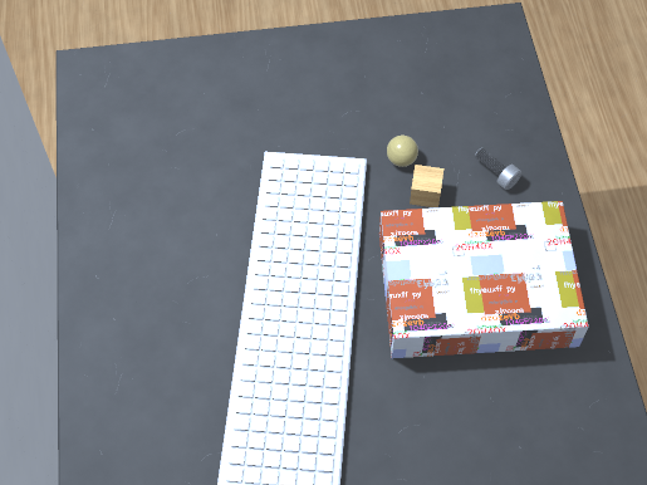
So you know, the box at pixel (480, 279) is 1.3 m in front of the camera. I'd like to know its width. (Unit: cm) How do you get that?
Distance from the camera = 130.0 cm (as stated)
Edges: (385, 284), (576, 273)
Size in the image = sqrt((576 - 385)**2 + (284 - 273)**2) = 191 px
Focal length ~ 1090 px
Actual size = distance from the camera * size in the image / focal length = 130.0 * 191 / 1090 = 22.8 cm
